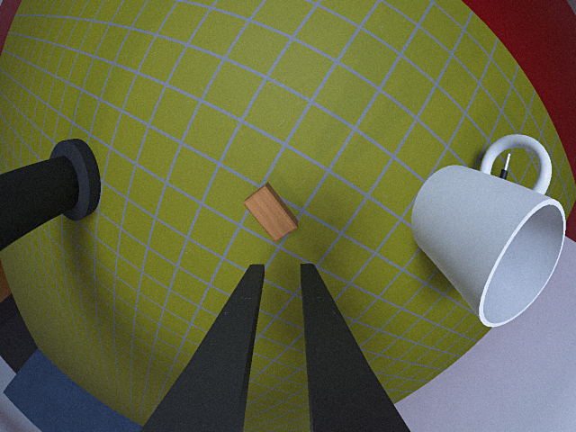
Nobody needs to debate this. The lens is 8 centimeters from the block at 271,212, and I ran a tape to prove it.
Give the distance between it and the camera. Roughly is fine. The depth of the block at 271,212 is 8 centimeters.
